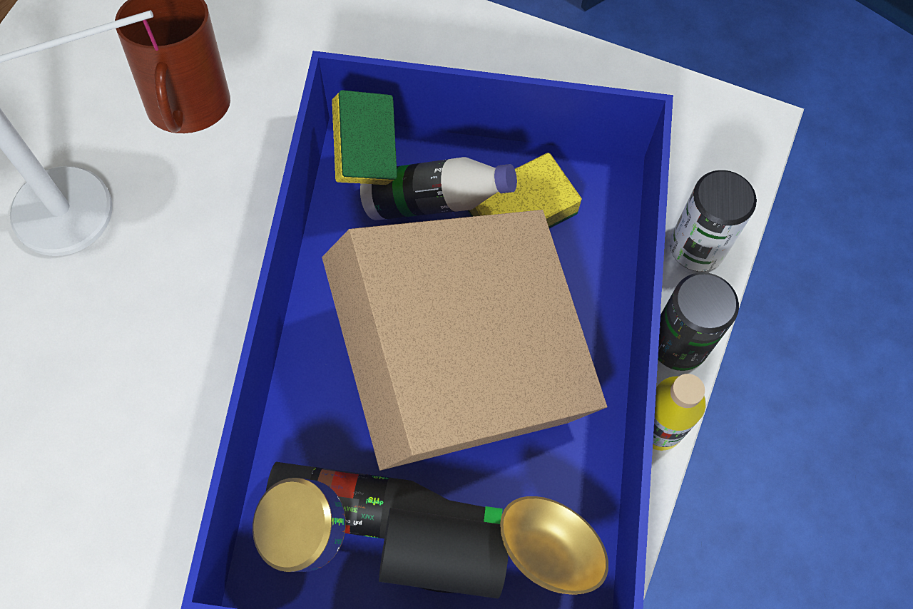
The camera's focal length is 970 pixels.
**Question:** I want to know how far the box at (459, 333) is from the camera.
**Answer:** Roughly 0.922 meters.

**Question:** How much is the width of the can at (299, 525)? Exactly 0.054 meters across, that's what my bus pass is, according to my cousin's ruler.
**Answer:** I'd put it at 0.089 meters.

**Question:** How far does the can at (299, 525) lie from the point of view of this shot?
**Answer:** I'd estimate 0.888 meters.

